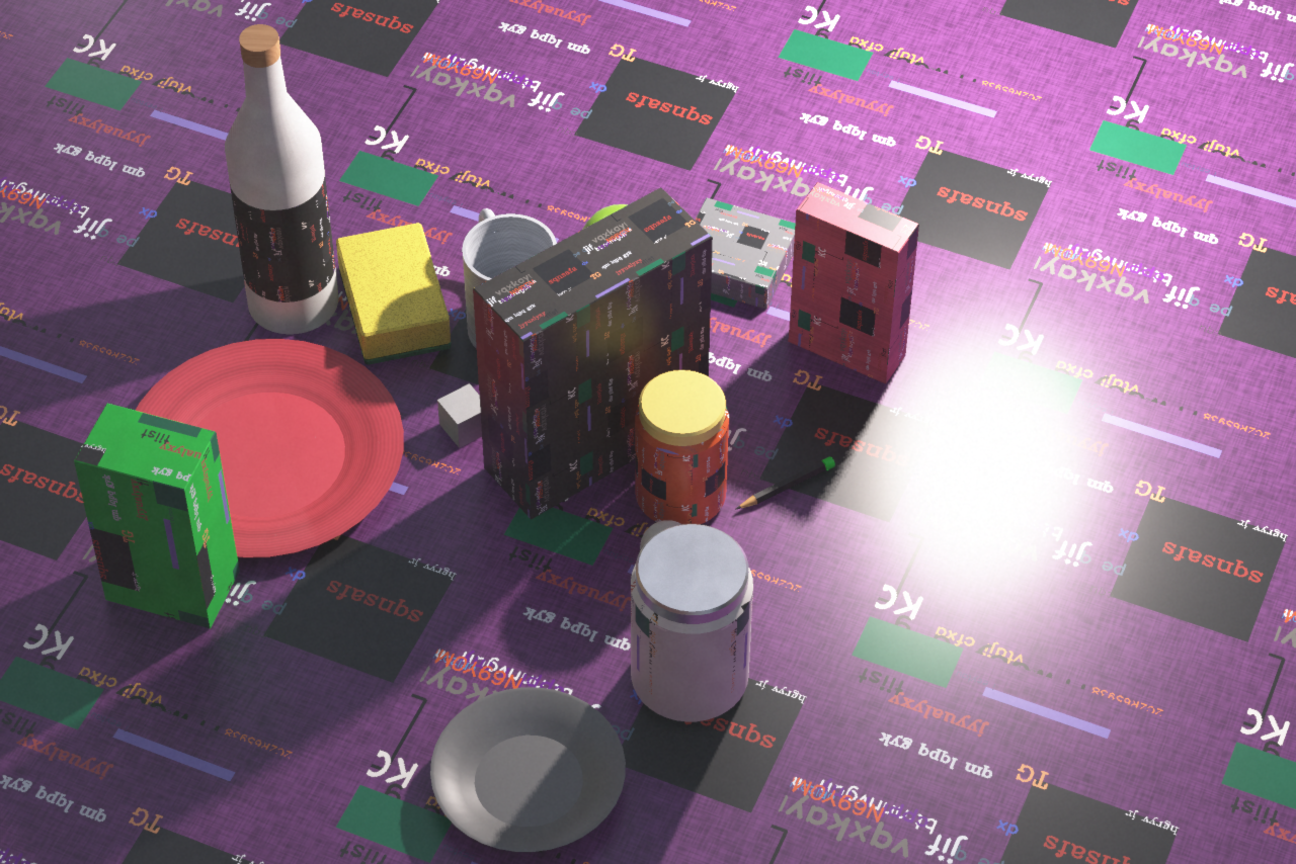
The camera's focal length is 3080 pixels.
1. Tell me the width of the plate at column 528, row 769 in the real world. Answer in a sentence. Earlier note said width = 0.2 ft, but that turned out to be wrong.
The true width of the plate at column 528, row 769 is 0.5 ft.
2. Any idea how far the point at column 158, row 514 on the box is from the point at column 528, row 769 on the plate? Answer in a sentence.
Going straight from the point at column 158, row 514 on the box to the point at column 528, row 769 on the plate covers 1.1 ft.
